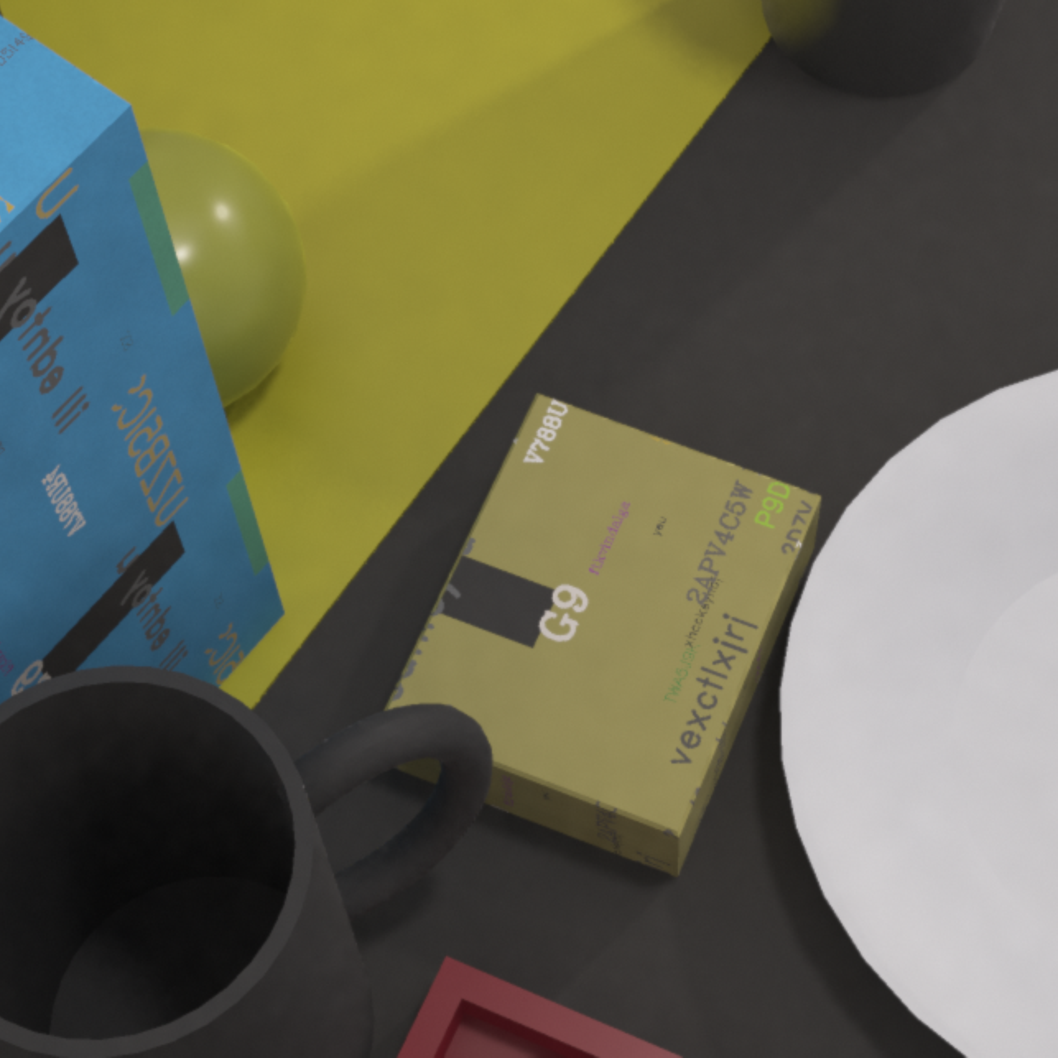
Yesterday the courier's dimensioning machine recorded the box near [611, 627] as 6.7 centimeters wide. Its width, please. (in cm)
6.7 centimeters.
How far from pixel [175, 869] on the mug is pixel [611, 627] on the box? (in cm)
10.1 centimeters.
